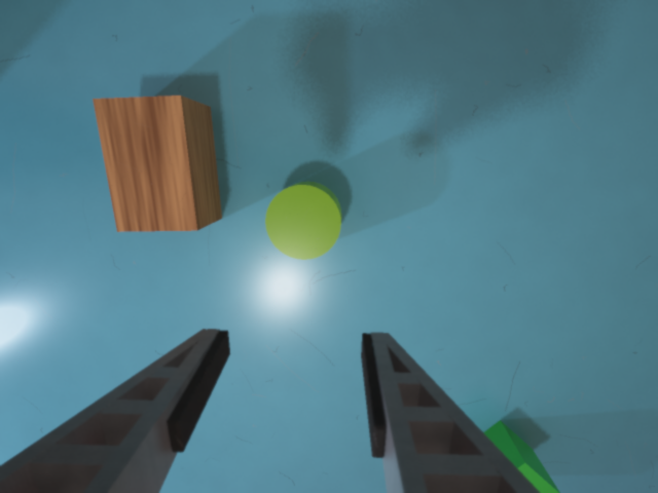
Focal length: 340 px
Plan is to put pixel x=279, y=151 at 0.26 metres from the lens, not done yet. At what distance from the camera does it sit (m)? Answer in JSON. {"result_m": 0.199}
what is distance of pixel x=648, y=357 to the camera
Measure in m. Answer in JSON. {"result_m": 0.22}
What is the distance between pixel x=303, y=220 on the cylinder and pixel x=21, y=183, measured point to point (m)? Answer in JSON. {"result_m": 0.181}
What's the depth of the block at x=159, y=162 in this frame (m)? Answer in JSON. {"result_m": 0.168}
